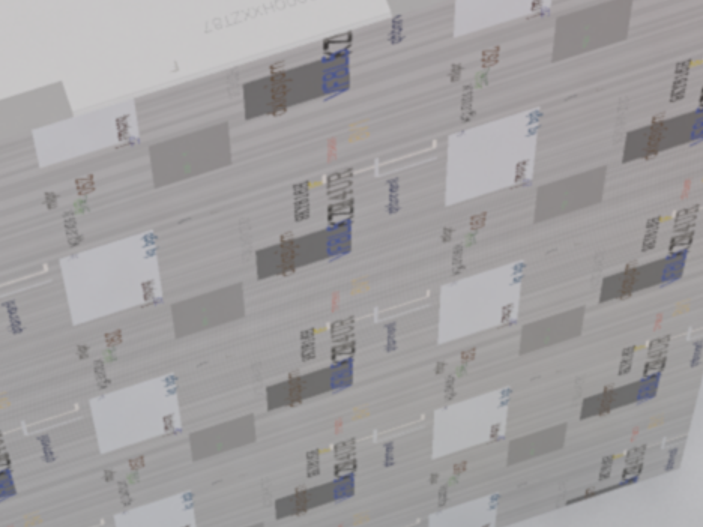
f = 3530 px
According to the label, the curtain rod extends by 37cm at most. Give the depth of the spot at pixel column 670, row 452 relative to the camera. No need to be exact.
90cm.
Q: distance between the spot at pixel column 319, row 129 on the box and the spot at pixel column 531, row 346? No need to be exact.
16cm.
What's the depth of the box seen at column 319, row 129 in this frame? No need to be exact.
64cm.
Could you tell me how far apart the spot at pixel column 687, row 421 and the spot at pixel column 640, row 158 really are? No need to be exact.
18cm.
